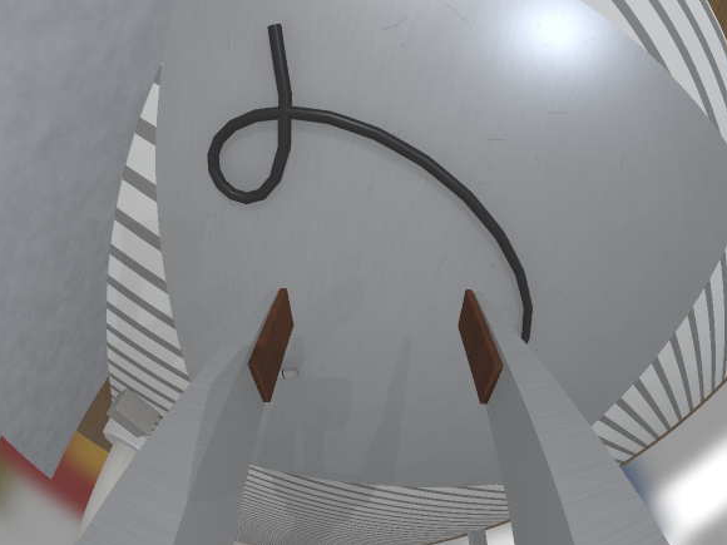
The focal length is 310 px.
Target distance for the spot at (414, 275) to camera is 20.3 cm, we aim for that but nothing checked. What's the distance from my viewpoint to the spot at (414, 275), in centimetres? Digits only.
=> 15.4
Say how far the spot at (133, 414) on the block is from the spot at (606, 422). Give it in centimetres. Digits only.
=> 52.1
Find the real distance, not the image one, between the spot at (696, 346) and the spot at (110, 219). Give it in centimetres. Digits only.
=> 116.2
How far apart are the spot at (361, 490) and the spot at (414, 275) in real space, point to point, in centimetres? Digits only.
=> 32.6
